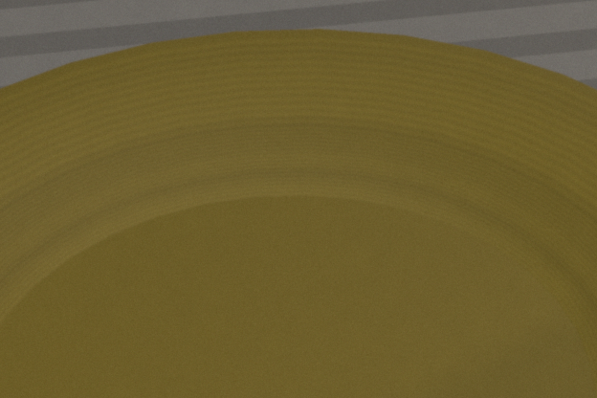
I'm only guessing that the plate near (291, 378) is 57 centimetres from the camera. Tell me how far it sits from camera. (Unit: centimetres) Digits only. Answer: 64
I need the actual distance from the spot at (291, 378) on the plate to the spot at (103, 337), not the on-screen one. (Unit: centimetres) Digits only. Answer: 4.1
